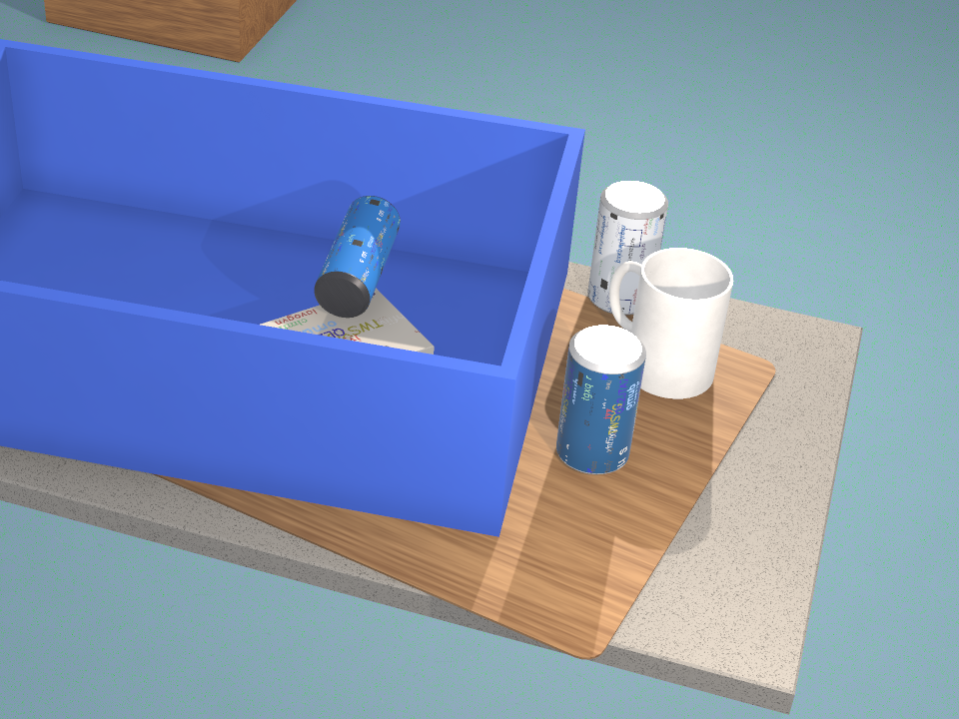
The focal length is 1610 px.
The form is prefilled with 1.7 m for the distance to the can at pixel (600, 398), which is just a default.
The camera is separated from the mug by 1.46 m.
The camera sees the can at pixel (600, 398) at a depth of 1.36 m.
